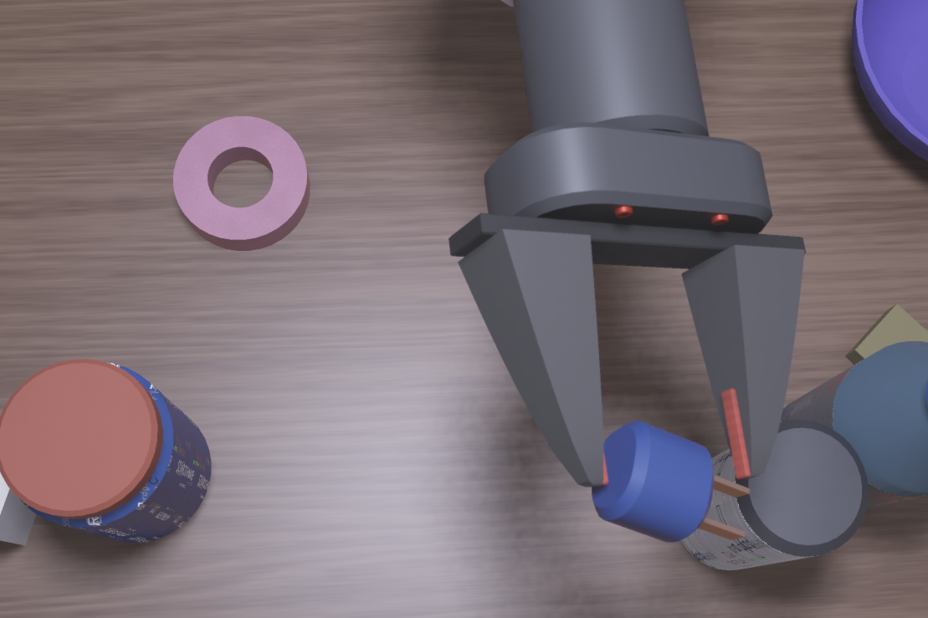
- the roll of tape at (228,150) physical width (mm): 64
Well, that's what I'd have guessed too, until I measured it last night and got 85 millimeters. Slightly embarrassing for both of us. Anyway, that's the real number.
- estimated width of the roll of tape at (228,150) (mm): 85
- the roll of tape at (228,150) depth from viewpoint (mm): 829
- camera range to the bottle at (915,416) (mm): 628
